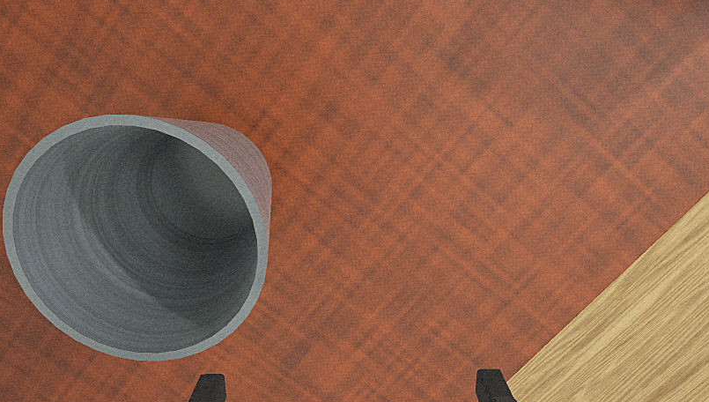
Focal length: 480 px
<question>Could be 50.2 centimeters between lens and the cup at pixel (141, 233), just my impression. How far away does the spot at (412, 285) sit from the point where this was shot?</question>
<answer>23.2 centimeters</answer>
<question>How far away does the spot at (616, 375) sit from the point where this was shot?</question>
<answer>100.8 centimeters</answer>
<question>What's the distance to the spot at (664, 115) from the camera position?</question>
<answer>20.8 centimeters</answer>
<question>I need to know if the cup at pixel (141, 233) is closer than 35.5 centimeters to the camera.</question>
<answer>yes</answer>
